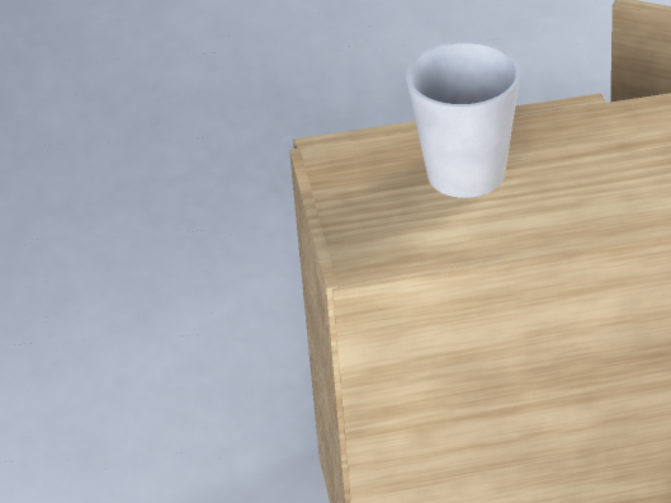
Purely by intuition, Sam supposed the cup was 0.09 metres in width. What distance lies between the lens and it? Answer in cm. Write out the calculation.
Real size ≈ 7.1 cm
Edge pixels: (415, 120), (513, 120)
Size in the image = 513 - 415 = 98 px
Focal length ≈ 2230 px
Distance from the camera = focal length × real size / size in the image = 2230 × 7.1 / 98 = 161.6 cm
